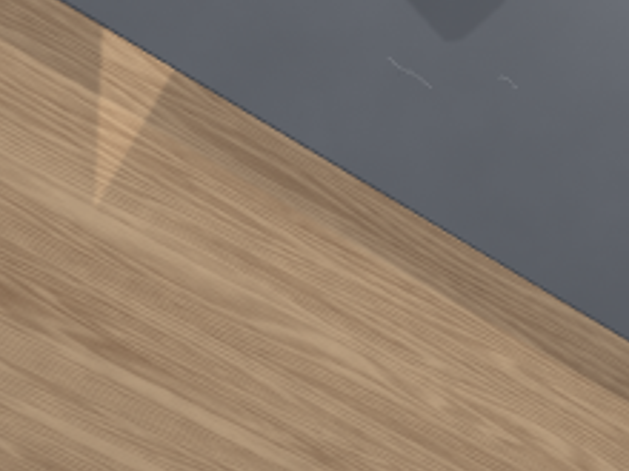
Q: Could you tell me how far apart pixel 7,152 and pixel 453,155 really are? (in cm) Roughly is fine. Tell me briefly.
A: approx 86 cm
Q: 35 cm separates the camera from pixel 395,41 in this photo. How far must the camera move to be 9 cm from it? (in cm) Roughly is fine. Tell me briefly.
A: That comes to 26 cm.
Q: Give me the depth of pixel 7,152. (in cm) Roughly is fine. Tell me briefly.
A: 111 cm.
